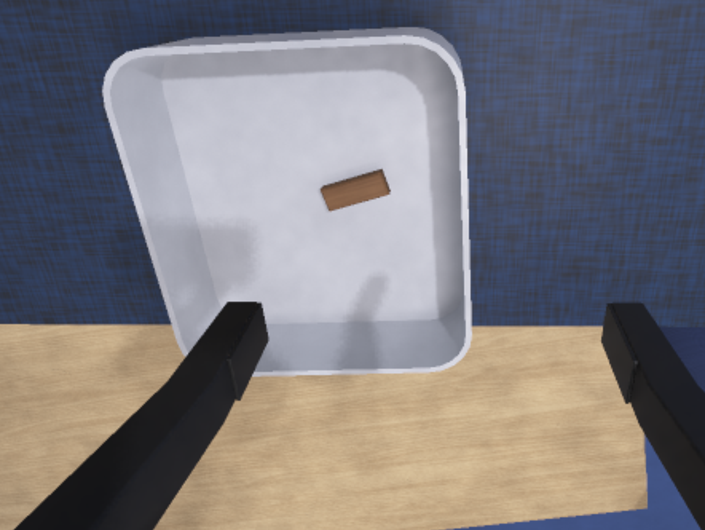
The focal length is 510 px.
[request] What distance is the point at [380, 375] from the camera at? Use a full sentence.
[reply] The range from the camera to the point at [380, 375] is 49.4 centimetres.
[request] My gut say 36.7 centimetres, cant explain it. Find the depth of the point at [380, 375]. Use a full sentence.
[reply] The z-distance from the camera to the point at [380, 375] is 49.4 centimetres.
